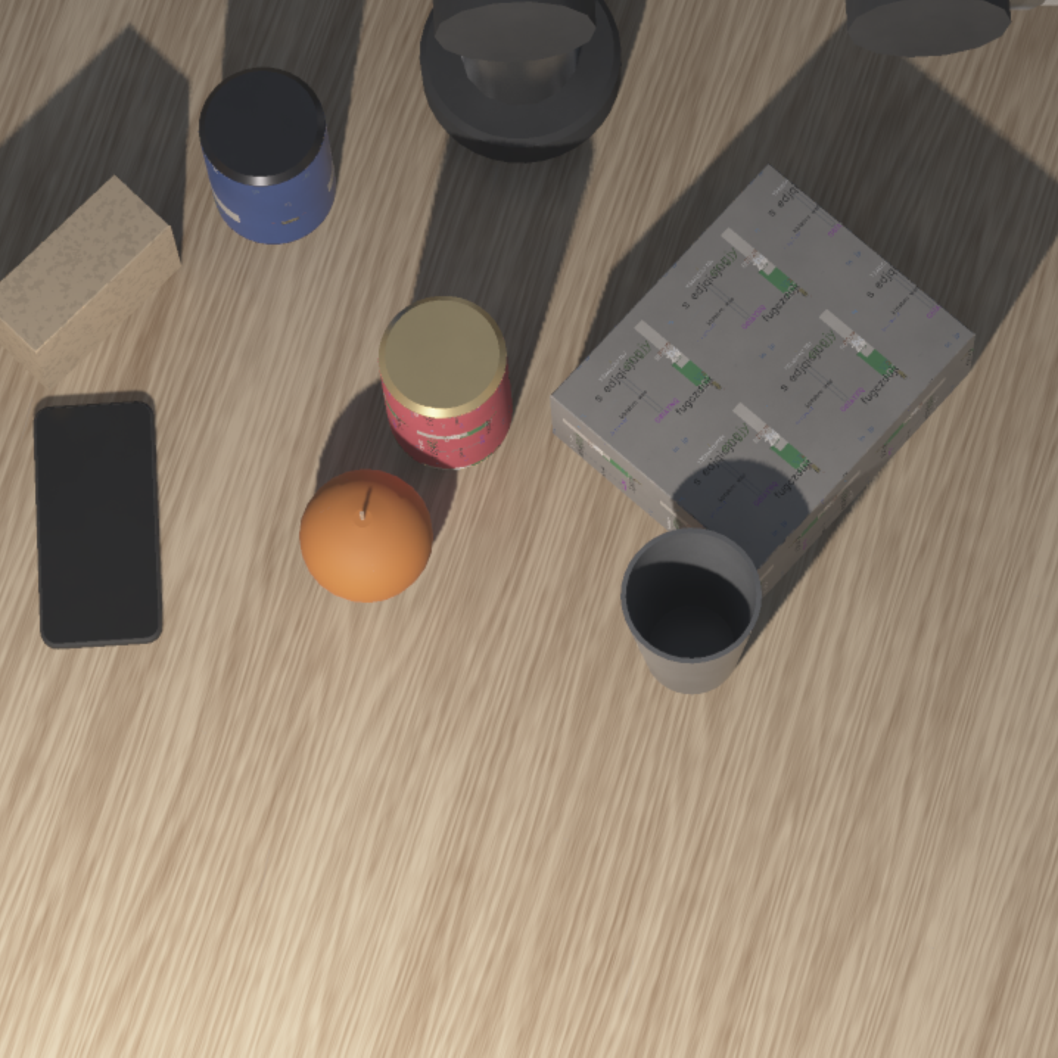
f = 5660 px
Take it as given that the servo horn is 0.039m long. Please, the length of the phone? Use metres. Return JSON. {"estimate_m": 0.15}
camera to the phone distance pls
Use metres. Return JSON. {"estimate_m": 3.33}
